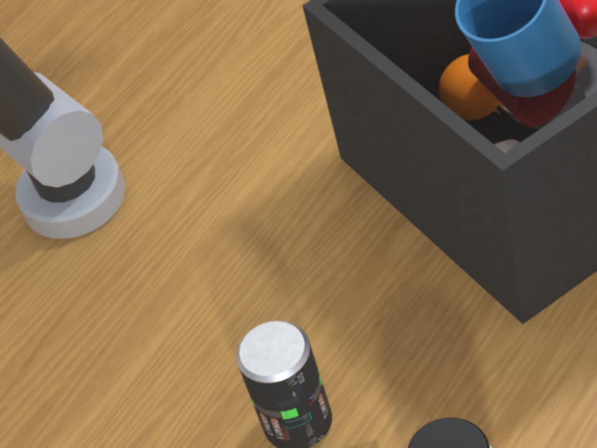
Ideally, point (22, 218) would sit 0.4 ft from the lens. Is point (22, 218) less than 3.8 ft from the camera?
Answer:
Nope.
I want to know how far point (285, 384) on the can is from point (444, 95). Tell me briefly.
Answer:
Straight line: 1.3 ft.
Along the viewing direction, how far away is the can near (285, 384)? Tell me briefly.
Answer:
Looks like 4.2 ft.
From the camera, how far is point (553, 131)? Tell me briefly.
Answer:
It's about 4.2 ft away.
